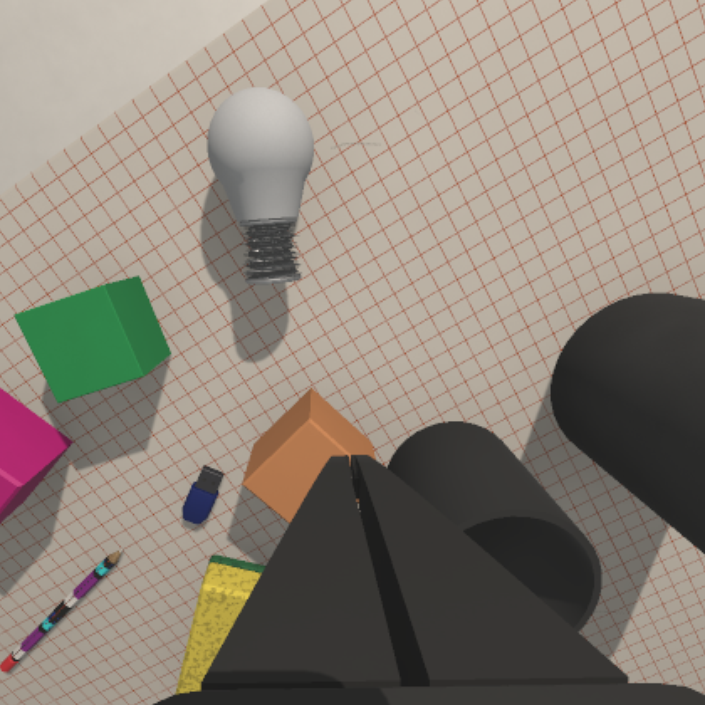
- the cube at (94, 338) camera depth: 19.3 cm
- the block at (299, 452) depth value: 20.8 cm
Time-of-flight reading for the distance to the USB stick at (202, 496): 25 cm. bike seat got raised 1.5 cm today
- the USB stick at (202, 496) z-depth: 25 cm
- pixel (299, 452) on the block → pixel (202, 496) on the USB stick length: 7.8 cm
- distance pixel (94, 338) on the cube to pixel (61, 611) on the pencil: 18.5 cm
